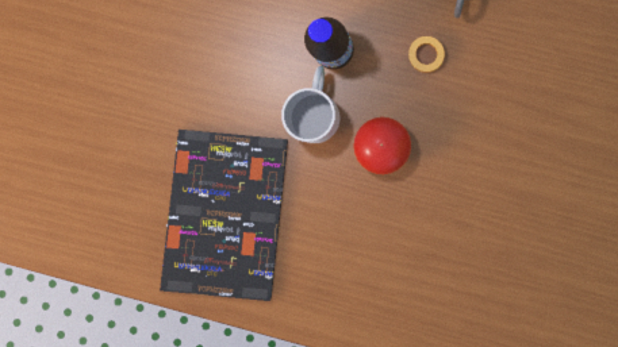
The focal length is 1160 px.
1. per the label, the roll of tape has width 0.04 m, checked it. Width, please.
0.04 m
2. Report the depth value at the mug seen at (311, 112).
1.32 m
